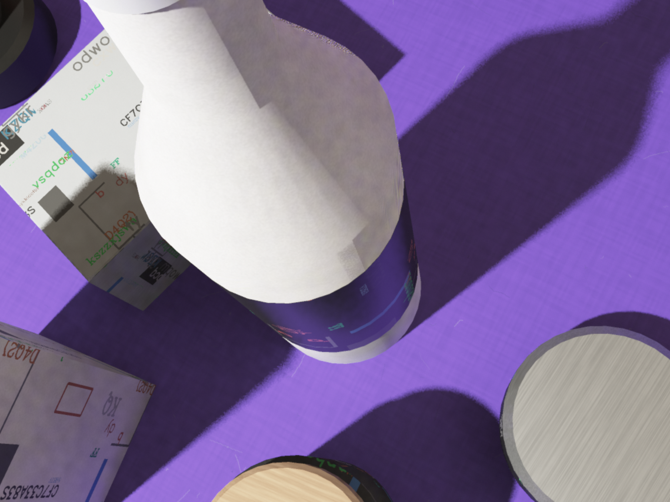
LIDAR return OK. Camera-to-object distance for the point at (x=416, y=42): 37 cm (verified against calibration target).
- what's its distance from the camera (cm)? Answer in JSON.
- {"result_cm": 37}
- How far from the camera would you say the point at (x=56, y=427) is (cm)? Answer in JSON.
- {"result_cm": 28}
